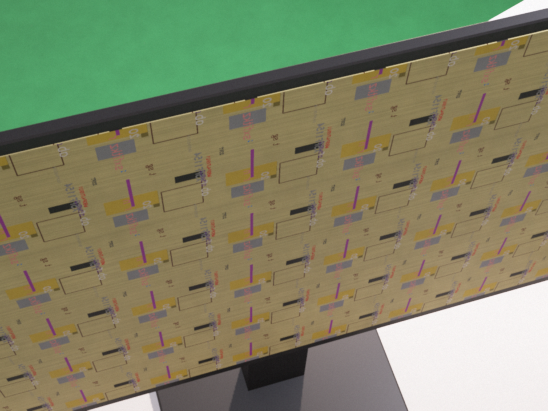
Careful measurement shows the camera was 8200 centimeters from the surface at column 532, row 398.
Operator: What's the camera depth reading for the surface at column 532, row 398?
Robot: Roughly 86.4 centimeters. The 8200 centimeters figure must have the wrong number or unit.
